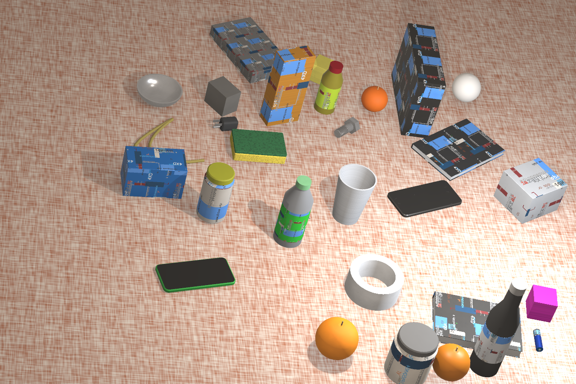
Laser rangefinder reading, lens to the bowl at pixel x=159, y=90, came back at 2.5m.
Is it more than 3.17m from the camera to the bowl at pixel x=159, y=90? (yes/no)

No.

